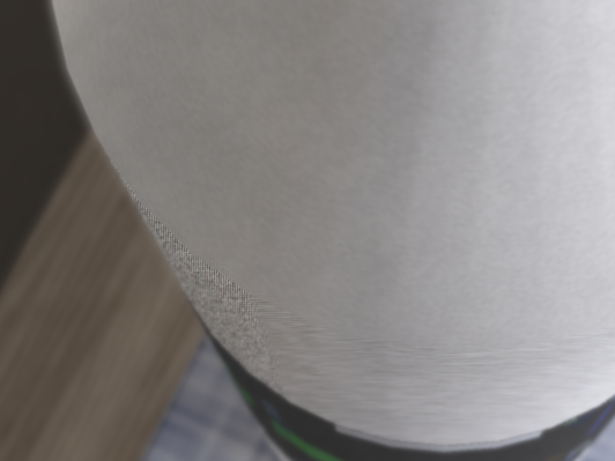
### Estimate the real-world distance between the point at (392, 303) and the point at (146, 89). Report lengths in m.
0.032 m

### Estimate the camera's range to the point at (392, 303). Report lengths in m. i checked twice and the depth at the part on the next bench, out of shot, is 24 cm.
0.174 m

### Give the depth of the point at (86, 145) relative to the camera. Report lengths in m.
1.069 m

